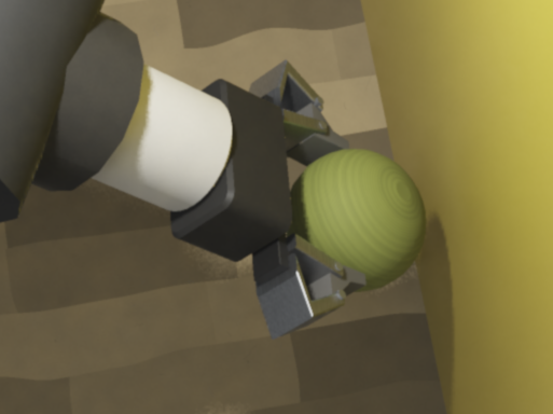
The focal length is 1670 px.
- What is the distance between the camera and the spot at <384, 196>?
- Approx. 80 centimetres.
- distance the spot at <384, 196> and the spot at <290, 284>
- Approx. 7 centimetres.
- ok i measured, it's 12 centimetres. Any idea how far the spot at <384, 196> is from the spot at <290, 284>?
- 12 centimetres.
